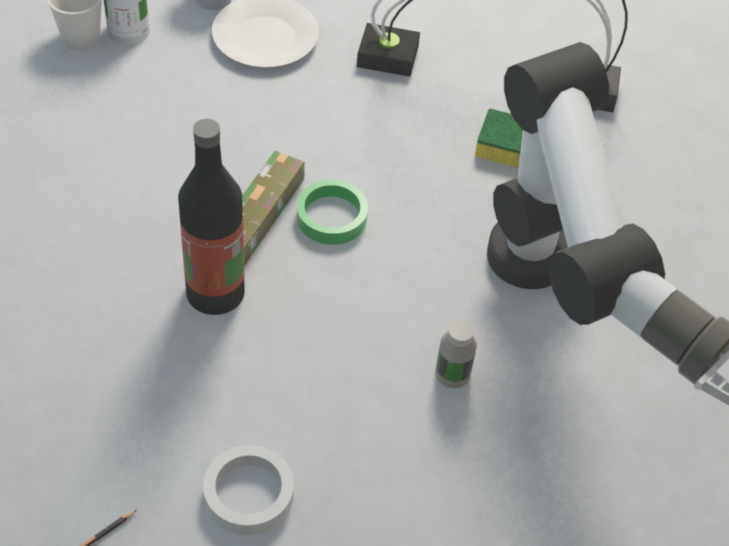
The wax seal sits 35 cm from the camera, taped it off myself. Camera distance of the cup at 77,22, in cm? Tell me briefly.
Somewhere near 190 cm.
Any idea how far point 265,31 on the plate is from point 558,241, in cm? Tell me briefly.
Estimated: 59 cm.
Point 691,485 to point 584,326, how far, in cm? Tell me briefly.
It's about 25 cm.
